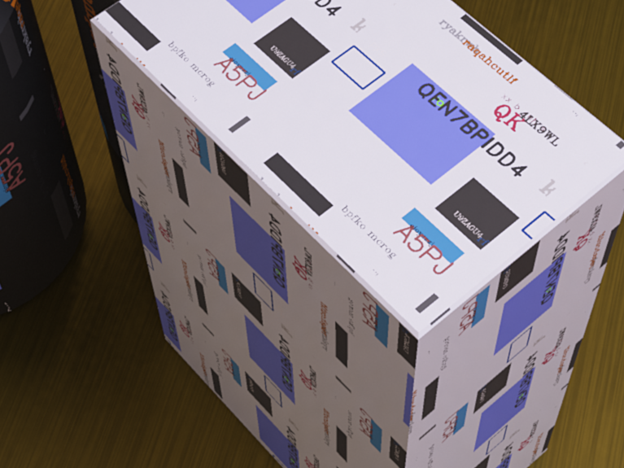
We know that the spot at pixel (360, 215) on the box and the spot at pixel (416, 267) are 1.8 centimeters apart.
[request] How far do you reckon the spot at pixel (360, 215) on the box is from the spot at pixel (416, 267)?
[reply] 1.8 centimeters
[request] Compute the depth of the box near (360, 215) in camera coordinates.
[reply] 31.6 centimeters
